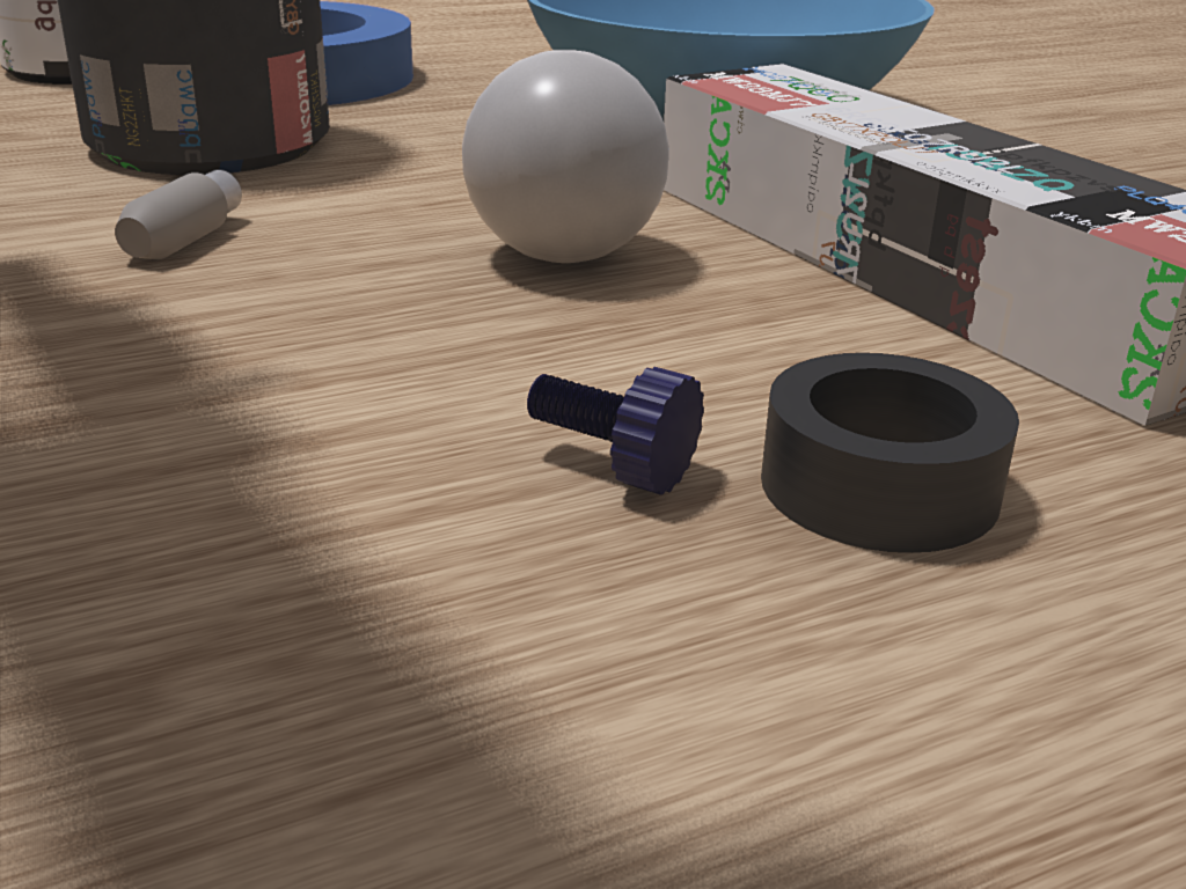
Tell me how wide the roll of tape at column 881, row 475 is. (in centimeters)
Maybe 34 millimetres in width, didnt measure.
roughly 4.5 centimeters
